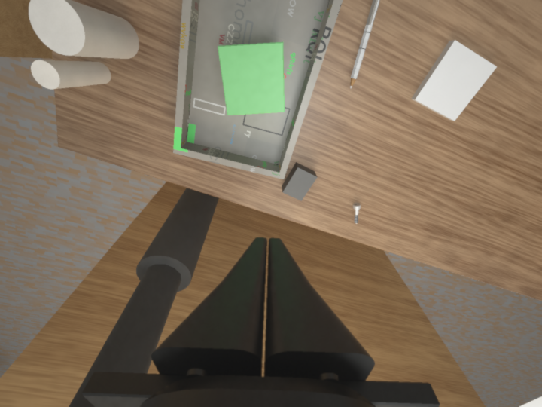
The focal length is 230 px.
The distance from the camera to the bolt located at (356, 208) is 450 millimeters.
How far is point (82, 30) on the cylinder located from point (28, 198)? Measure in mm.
2192 millimeters.
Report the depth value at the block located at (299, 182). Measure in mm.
405 millimeters.
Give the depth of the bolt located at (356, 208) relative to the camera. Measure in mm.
450 millimeters.
